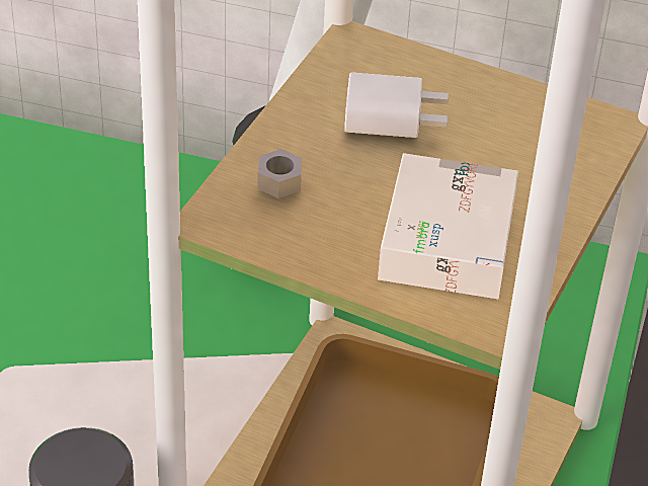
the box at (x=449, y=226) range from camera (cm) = 97
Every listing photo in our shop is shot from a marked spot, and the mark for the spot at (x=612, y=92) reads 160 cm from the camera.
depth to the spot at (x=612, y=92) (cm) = 160
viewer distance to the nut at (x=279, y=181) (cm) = 106.2
